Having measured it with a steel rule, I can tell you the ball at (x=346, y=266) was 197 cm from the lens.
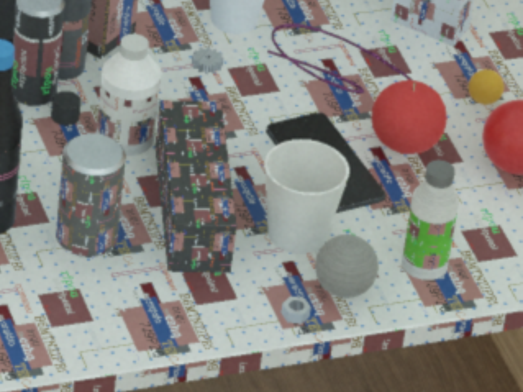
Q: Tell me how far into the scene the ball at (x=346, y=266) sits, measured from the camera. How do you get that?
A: Distance ~ 197.0 cm, as given
Answer: 197.0 cm
